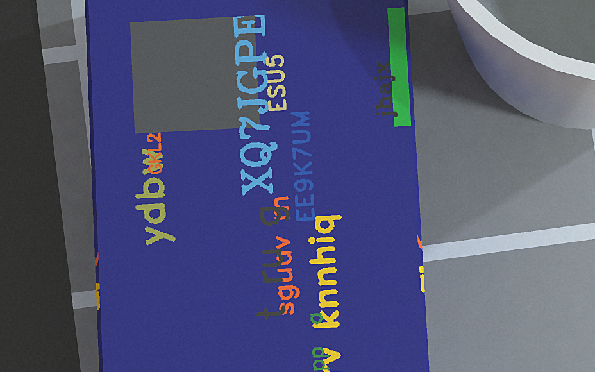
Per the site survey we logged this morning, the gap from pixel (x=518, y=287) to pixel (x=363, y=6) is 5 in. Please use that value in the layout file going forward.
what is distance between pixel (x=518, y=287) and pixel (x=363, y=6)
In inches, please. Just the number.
5
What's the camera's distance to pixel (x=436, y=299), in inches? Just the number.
35
